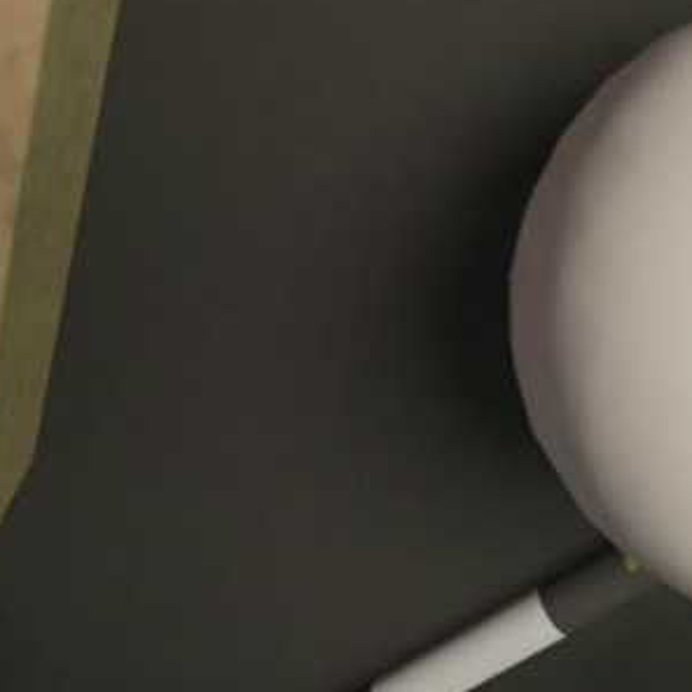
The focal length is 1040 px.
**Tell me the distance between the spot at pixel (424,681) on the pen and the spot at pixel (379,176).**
7.3 centimeters

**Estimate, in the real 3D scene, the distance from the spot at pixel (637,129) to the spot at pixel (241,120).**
5.1 centimeters

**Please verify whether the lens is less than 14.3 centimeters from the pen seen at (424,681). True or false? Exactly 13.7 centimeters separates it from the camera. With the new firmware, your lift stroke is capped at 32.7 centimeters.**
True

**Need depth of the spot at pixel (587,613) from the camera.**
12.8 centimeters

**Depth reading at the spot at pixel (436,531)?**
13.2 centimeters

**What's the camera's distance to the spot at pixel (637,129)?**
7.2 centimeters

